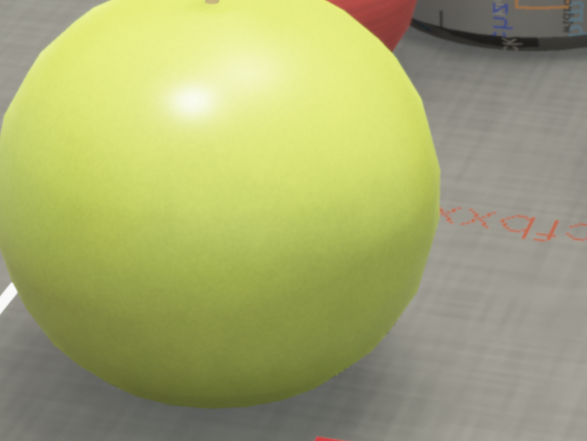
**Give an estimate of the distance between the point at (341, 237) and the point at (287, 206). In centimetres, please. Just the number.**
1.1

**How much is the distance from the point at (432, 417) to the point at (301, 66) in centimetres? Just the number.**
6.9

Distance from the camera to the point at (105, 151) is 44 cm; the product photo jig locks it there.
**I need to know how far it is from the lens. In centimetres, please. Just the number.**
44

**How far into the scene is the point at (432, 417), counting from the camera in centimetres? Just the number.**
47.5

